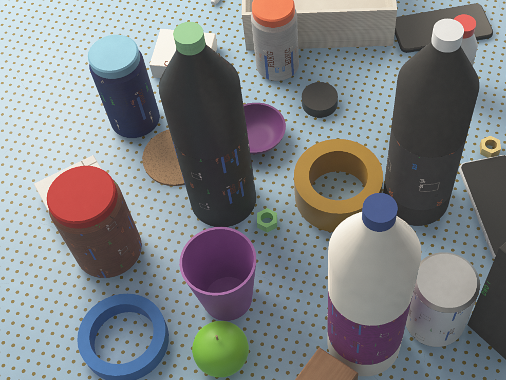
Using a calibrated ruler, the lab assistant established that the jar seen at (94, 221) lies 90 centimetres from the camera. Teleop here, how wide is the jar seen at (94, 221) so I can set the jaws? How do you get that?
Distance from the camera ~ 90.0 cm (your figure)
Edges: (62, 238), (127, 205)
Span in the image = sqrt((127 - 62)**2 + (238 - 205)**2) = 73 px
Focal length ~ 780 px
Real span = distance from the camera * span in the image / focal length = 90.0 * 73 / 780 = 8.4 cm
